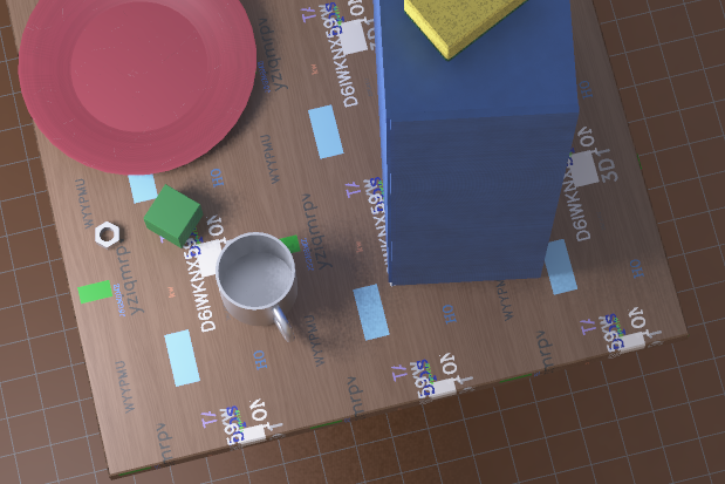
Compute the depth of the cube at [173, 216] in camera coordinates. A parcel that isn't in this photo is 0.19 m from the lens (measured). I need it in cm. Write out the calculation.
Actual size: about 5.2 cm
Edges: (152, 203), (193, 228)
Apparent size = sqrt((193 - 152)^2 + (228 - 203)^2) = 48 px
Focal length: about 2520 px
Depth = focal length * actual size / apparent size = 2520 * 5.2 / 48 = 273.0 cm
